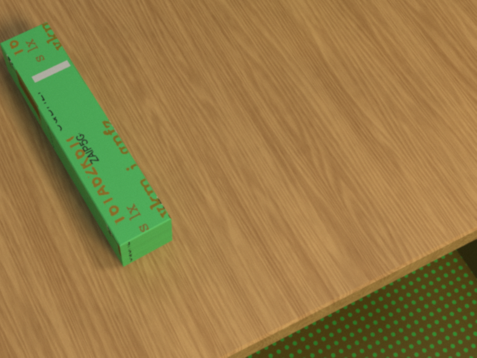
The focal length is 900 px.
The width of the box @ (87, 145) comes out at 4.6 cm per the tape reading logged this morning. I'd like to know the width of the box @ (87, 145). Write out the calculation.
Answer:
True span = 4.6 cm (from the question)
Answer: 4.6 cm
